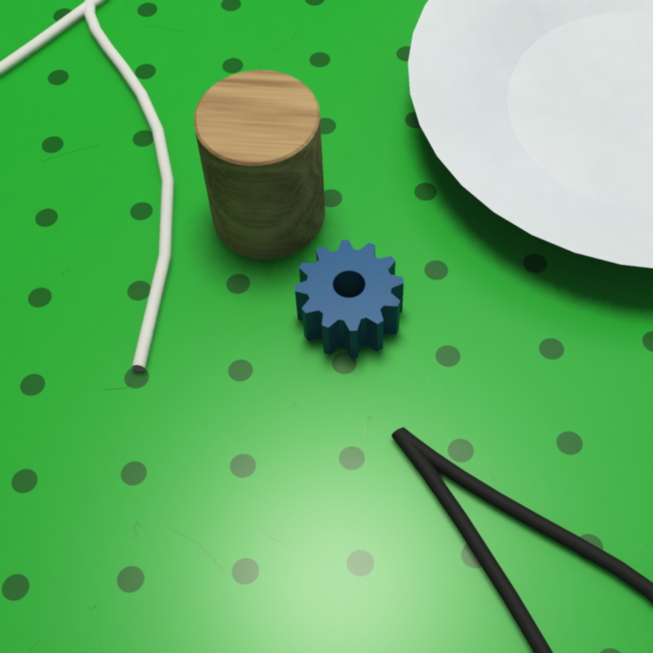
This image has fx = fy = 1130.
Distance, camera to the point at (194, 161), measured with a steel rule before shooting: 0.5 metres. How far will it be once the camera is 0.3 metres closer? 0.2 metres.
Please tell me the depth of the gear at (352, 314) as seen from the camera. Approx. 0.431 metres.
